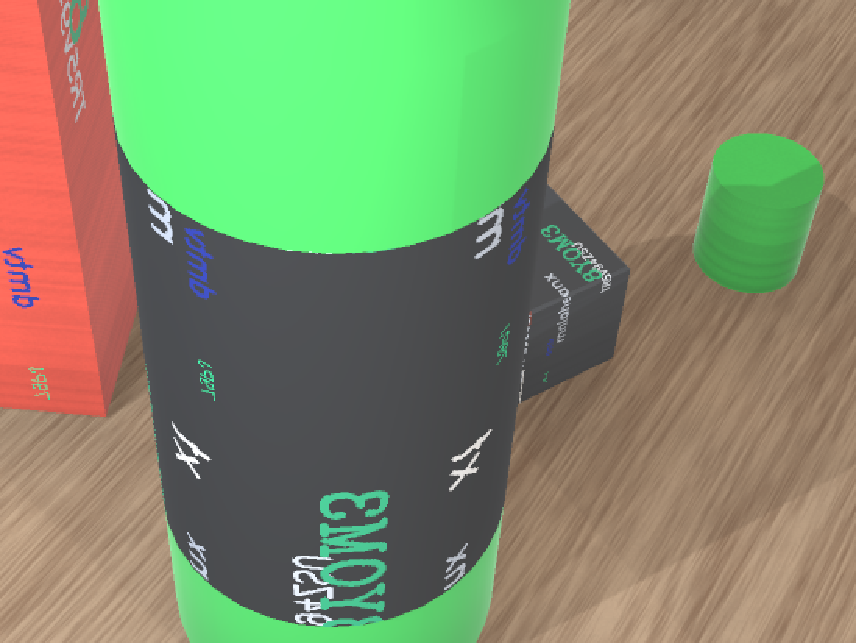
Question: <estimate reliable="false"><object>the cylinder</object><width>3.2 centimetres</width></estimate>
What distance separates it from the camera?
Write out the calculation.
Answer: True size ~ 3.0 cm
Edge pixels: (704, 200), (810, 226)
Size in the image = sqrt((810 - 704)**2 + (226 - 200)**2) = 109 px
Focal length ~ 1540 px
Depth = focal length * true size / size in the image = 1540 * 3.0 / 109 = 42.4 cm
